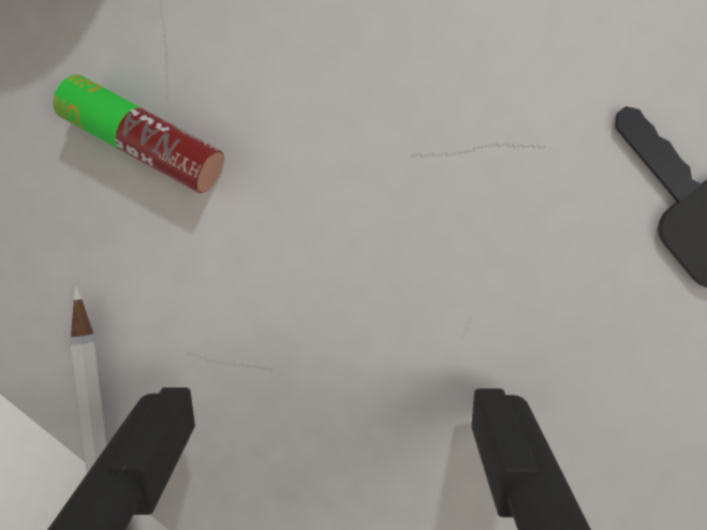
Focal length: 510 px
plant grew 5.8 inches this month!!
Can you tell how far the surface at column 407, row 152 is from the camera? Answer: approx. 5.9 inches
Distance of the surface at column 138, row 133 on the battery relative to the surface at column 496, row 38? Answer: approx. 4.1 inches
